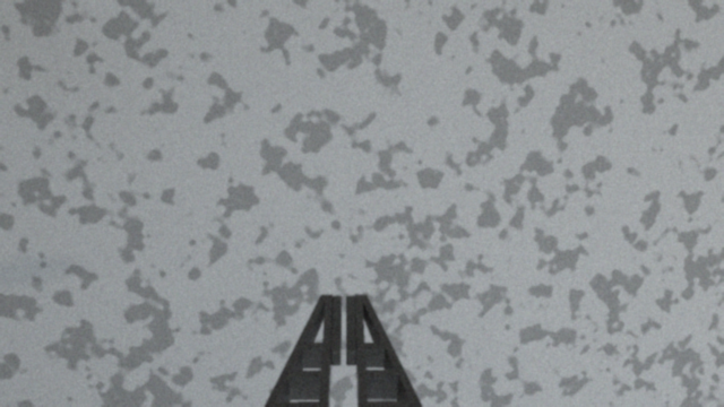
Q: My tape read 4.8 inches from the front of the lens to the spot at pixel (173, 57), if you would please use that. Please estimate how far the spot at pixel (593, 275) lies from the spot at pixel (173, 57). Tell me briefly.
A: Straight line: 5 inches.
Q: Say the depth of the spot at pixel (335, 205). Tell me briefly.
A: It's 5.3 inches away.
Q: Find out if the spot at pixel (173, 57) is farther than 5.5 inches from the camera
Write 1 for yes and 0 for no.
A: 0
